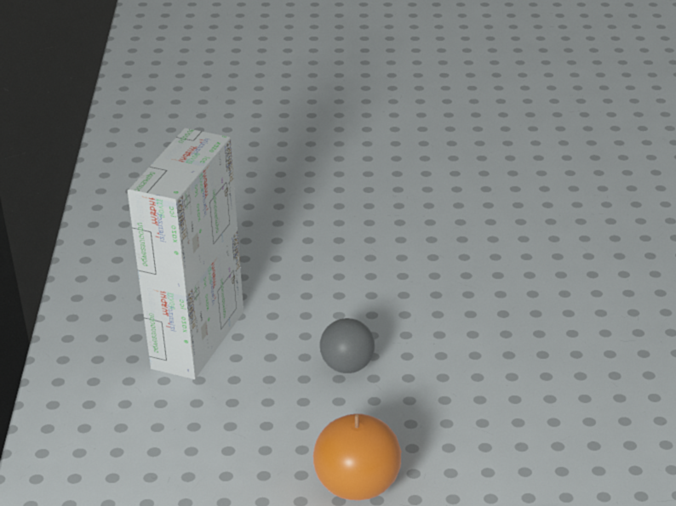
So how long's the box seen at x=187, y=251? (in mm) Somewhere around 184 millimeters.
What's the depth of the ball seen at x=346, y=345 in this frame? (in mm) The depth is 1116 millimeters.
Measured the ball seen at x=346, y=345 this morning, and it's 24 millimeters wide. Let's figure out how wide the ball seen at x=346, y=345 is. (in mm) According to the information above, 24 millimeters.
